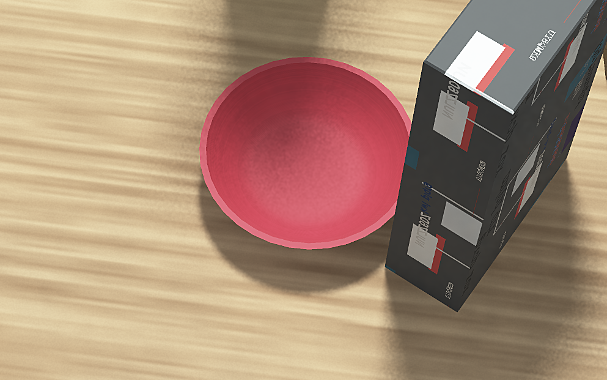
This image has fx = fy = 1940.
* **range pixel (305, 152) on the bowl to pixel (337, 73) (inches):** 1.5
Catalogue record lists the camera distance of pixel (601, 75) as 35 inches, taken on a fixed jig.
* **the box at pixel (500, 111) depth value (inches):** 26.9
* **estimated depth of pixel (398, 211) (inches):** 31.1
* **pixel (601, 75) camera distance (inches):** 35
